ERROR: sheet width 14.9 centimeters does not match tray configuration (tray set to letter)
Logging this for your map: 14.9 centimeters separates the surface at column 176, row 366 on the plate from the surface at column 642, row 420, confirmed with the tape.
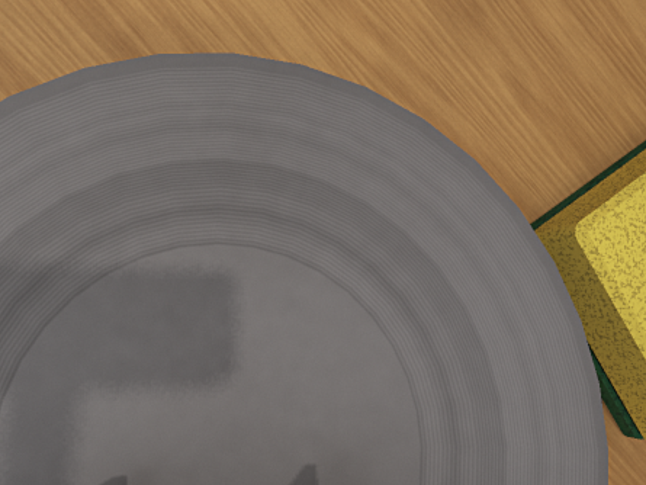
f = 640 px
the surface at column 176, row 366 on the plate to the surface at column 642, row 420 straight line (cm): 14.9
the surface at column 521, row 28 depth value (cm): 23.2
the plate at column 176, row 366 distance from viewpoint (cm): 16.9
